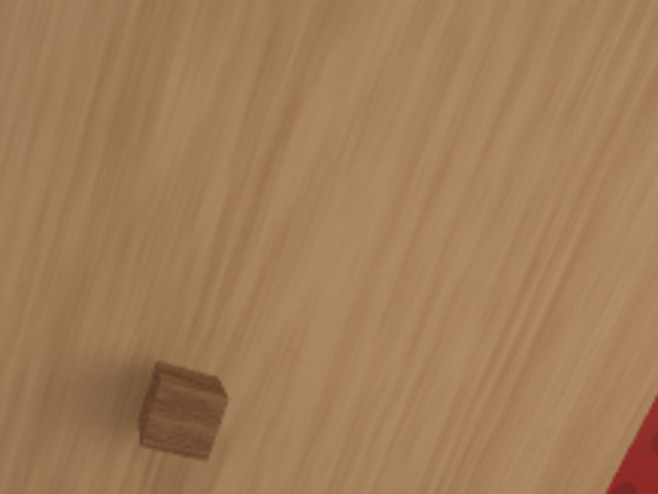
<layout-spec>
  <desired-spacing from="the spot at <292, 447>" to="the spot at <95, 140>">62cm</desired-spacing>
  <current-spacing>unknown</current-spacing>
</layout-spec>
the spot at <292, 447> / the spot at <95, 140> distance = 17.9cm
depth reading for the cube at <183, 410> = 28.1cm
